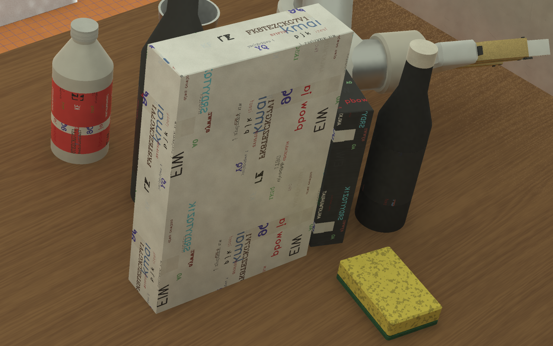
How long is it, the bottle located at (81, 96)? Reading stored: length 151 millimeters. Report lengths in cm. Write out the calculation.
Actual size = 15.1 cm (as stated)
Answer: 15.1 cm
